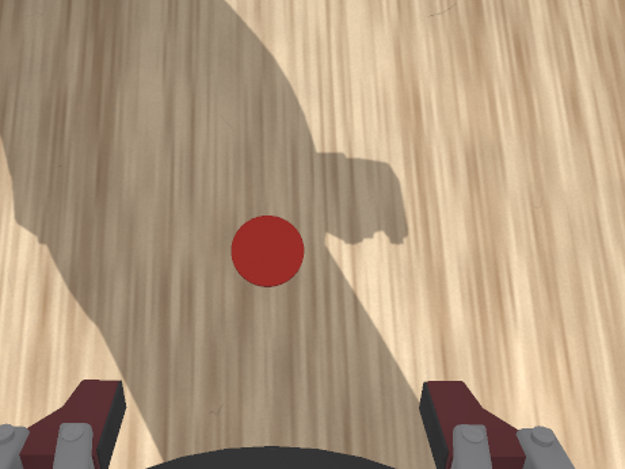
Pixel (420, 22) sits 0.23 m from the camera.
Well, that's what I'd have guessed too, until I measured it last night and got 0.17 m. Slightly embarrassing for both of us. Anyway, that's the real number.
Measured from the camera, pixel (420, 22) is 0.17 m away.
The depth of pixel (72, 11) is 0.164 m.
